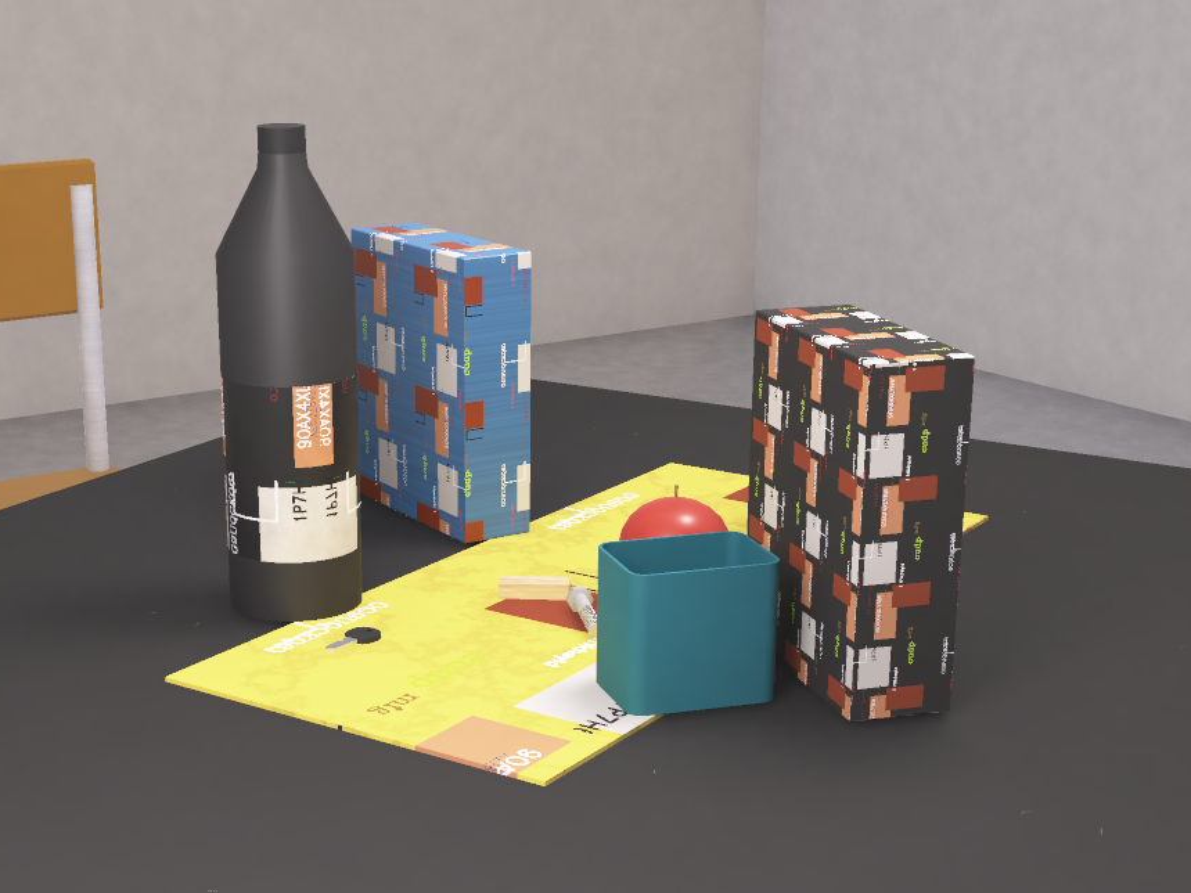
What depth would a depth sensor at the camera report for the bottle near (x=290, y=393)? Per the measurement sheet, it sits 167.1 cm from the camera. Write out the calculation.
Distance ≈ 167.1 cm (as stated)
Answer: 167.1 cm
